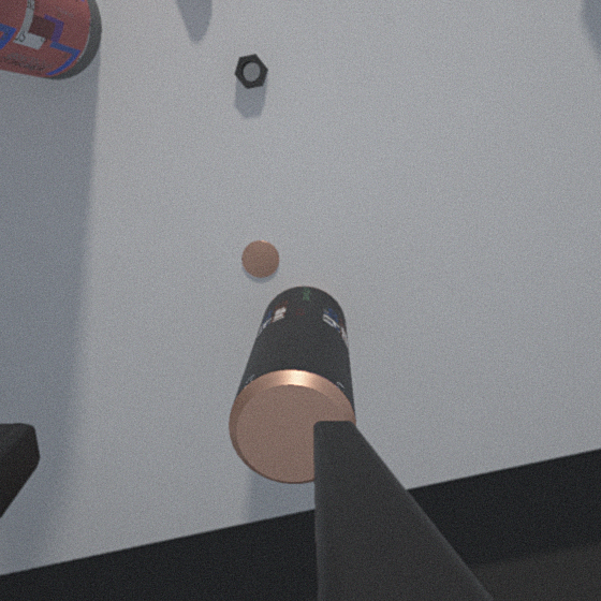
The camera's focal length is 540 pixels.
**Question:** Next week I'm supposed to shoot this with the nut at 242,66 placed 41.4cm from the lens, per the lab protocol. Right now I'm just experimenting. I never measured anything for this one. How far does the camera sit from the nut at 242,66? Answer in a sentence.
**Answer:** The distance between the lens and the nut at 242,66 is 29.5cm.

